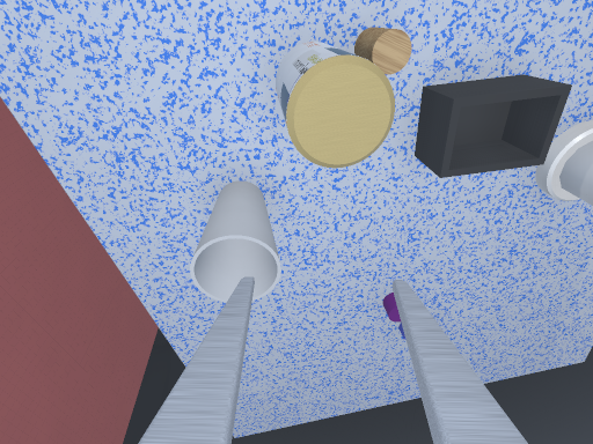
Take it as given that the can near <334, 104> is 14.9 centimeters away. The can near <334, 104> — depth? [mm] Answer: 149 millimetres
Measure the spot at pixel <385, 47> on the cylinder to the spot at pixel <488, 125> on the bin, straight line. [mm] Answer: 133 millimetres
